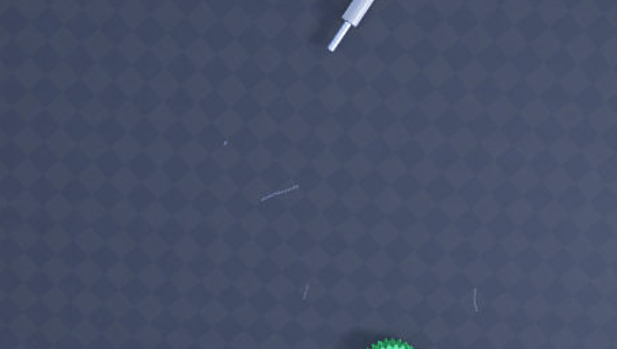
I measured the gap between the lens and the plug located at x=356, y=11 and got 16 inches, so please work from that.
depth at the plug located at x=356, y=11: 16 inches
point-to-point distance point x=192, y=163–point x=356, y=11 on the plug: 5 inches
